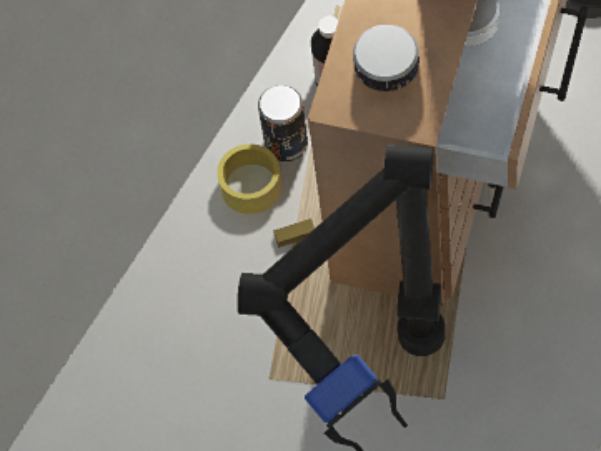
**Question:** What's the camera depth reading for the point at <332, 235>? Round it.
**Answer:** around 293cm

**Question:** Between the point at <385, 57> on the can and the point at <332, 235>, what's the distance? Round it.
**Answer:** around 26cm

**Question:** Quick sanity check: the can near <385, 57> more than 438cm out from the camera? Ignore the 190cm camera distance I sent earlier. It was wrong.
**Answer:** no

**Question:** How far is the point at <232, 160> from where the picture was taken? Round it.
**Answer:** around 353cm

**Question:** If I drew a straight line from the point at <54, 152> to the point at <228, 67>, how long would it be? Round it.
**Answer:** around 39cm

